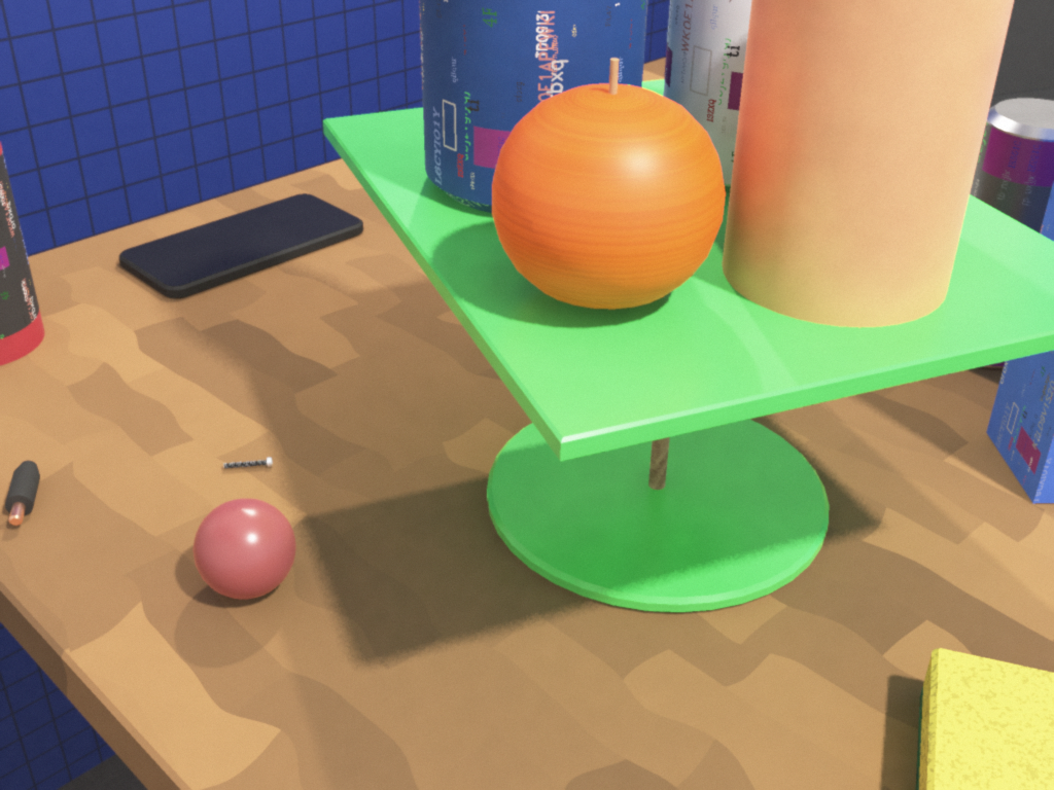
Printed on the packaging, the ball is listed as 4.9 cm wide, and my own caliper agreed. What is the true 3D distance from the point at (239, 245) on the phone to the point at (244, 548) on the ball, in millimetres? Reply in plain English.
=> In the real scene, the point at (239, 245) on the phone and the point at (244, 548) on the ball are separated by 411mm, point to point.
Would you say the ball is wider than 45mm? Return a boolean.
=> true
